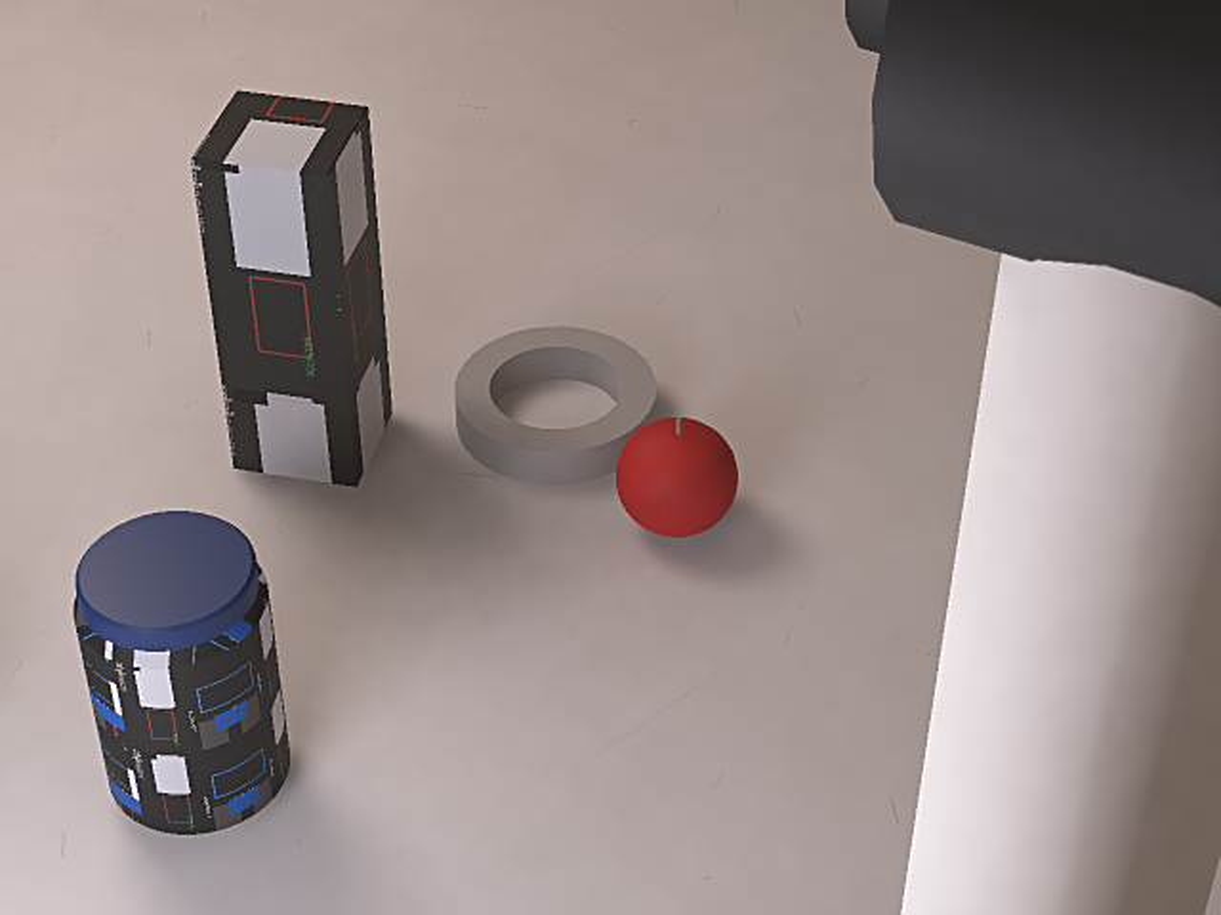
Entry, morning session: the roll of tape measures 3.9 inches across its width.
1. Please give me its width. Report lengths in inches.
Using the given value, 3.9 inches.
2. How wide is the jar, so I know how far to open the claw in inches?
2.9 inches wide.
